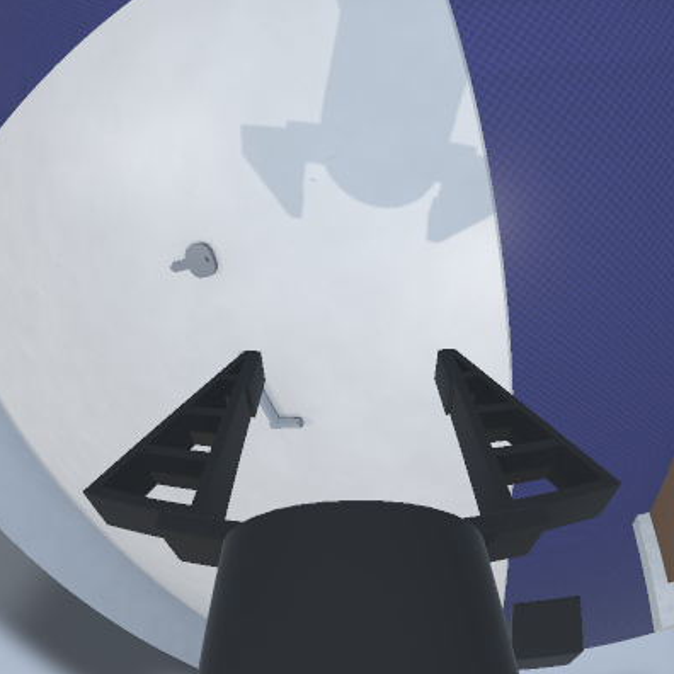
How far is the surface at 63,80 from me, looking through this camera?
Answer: 20.9 centimetres
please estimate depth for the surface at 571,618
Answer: 153.2 centimetres
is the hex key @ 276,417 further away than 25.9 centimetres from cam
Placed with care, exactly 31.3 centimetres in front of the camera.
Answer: yes
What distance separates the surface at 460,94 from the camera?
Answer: 15.7 centimetres
